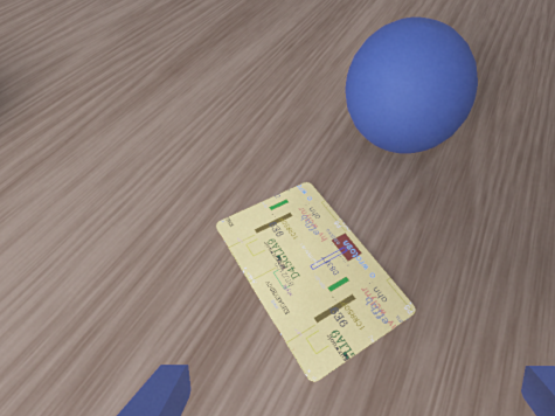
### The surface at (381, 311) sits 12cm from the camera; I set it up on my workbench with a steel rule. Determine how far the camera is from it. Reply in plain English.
It's 12cm.

